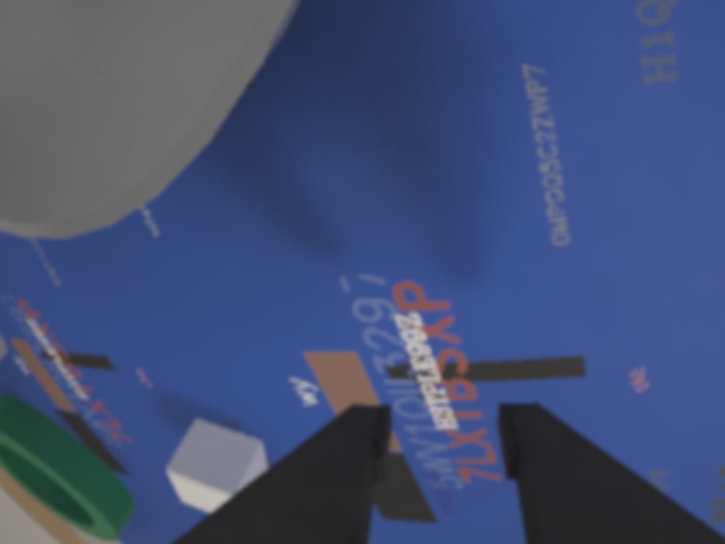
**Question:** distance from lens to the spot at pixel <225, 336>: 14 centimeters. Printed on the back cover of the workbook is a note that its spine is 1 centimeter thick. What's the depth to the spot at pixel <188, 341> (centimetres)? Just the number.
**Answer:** 14.7

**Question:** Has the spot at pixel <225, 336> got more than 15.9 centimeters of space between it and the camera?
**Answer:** no

